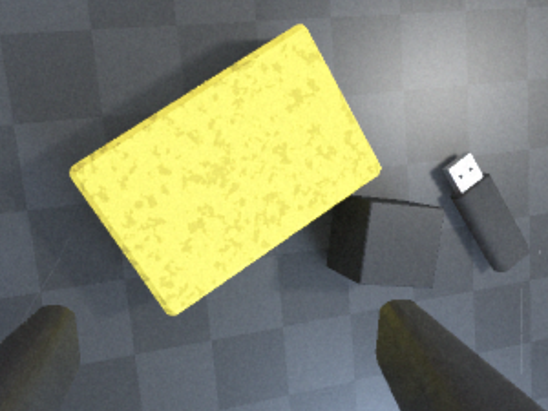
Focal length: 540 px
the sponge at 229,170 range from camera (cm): 17.6
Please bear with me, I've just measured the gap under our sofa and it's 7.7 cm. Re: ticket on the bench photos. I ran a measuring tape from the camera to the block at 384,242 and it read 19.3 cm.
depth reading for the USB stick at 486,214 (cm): 22.9
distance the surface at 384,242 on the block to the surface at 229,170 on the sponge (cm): 6.1
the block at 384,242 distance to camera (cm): 19.3
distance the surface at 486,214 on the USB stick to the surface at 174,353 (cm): 13.8
